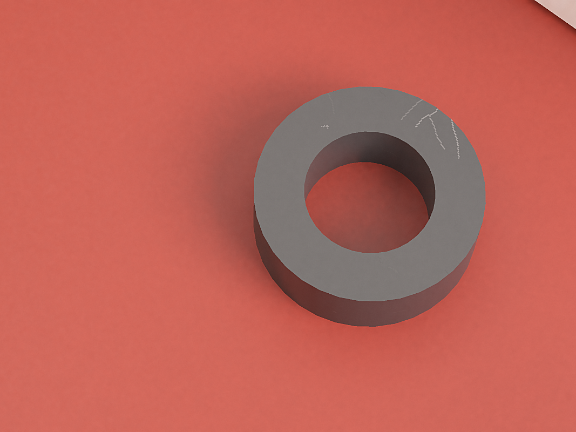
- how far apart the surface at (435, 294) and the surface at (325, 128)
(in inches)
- 1.9 inches
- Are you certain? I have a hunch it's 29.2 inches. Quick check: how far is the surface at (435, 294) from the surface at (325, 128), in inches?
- 1.9 inches
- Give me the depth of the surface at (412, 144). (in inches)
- 18.6 inches
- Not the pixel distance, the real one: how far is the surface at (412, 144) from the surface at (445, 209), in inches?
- 0.7 inches
